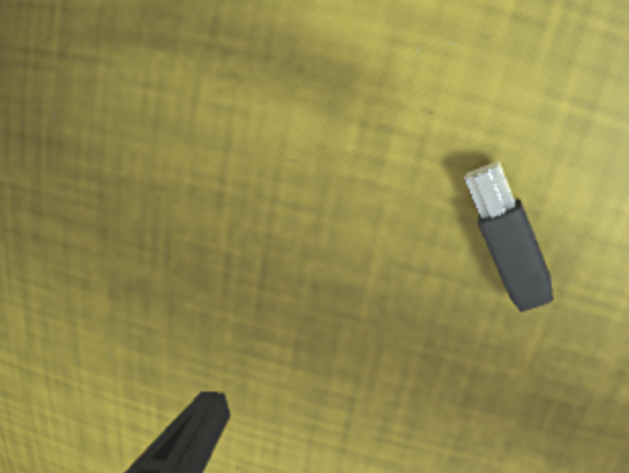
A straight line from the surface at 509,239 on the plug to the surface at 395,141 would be 50 millimetres long.
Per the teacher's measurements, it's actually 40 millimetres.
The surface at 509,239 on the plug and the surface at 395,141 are 40 millimetres apart.
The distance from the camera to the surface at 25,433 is 259 millimetres.
